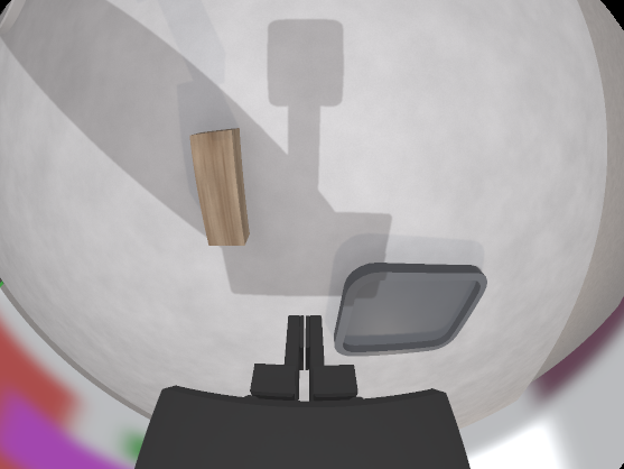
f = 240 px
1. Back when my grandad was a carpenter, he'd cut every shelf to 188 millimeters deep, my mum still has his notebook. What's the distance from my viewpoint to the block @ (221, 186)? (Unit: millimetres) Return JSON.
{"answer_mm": 127}
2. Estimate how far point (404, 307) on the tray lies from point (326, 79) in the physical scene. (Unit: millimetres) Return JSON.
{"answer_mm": 185}
